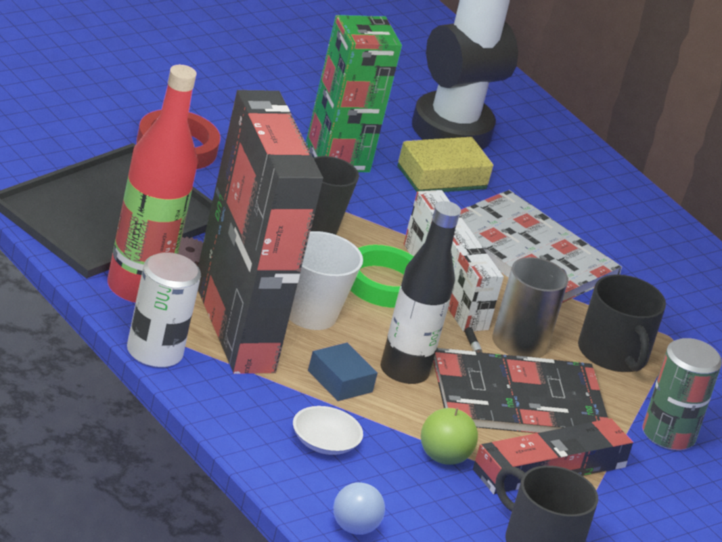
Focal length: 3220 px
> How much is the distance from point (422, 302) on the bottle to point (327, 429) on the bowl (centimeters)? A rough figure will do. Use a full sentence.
Measured in 3D, the distance from point (422, 302) on the bottle to point (327, 429) on the bowl is 19 centimeters.
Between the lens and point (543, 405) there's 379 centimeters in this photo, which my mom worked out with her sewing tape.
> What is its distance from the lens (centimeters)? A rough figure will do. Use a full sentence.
Seen from the camera, point (543, 405) lies at a depth of 379 centimeters.
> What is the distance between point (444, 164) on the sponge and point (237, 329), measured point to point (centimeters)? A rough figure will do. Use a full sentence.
Point (444, 164) on the sponge and point (237, 329) are 53 centimeters apart.
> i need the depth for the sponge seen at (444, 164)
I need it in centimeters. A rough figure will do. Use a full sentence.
The sponge seen at (444, 164) has a depth from the camera of 414 centimeters.
